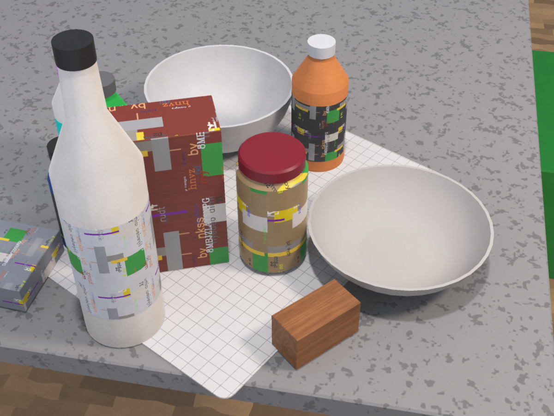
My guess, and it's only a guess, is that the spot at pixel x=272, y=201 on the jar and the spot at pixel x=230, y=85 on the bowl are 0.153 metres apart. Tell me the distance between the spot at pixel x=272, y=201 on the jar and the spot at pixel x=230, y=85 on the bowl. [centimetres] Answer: 32.3 cm
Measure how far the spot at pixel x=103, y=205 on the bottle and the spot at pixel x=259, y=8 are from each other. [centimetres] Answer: 68.2 cm
